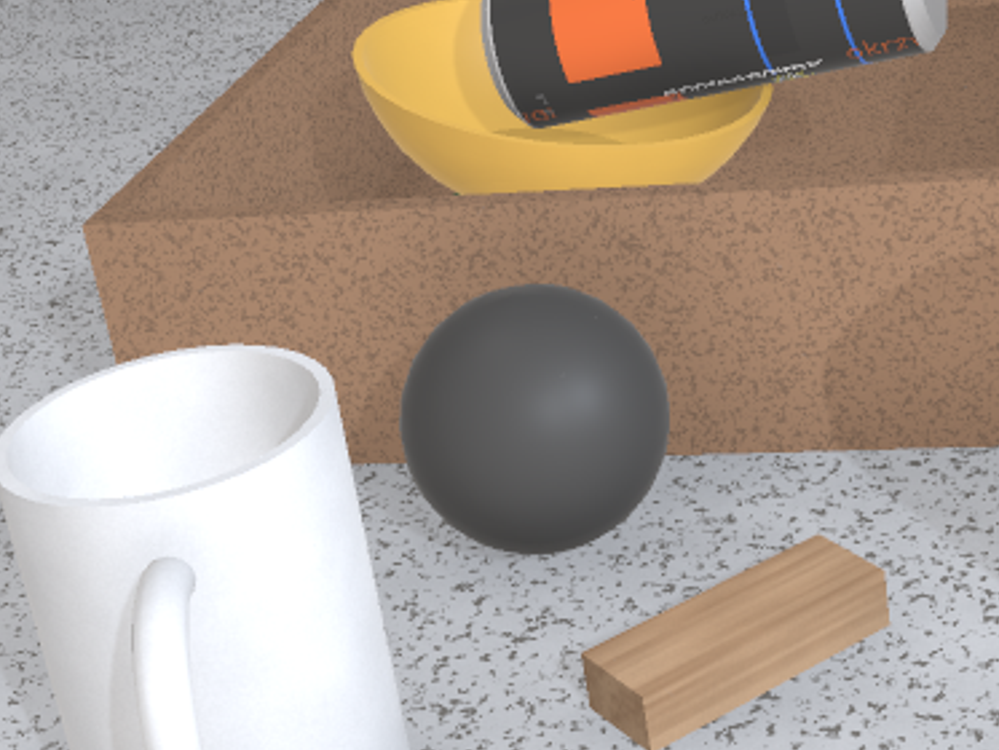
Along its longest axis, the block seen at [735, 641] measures 7.1 cm.
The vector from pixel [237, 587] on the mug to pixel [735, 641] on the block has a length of 11.3 cm.
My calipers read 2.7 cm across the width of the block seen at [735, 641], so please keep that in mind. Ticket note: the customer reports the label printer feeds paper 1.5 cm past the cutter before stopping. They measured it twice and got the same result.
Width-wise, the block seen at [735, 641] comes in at 2.7 cm.
